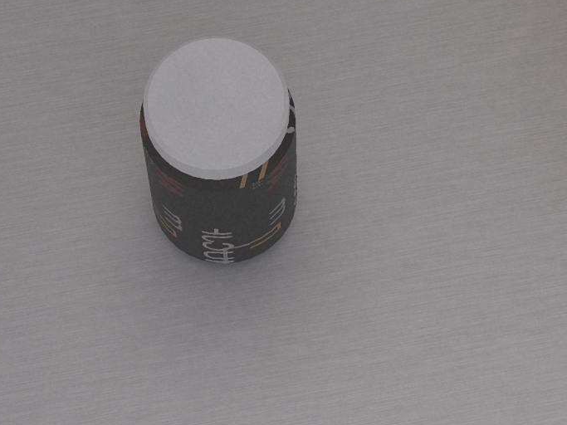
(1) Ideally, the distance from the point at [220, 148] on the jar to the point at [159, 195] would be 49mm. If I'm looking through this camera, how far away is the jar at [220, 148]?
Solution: 1050mm.
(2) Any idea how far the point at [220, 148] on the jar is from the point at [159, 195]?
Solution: 65mm.
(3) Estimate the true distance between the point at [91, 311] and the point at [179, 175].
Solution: 110mm.
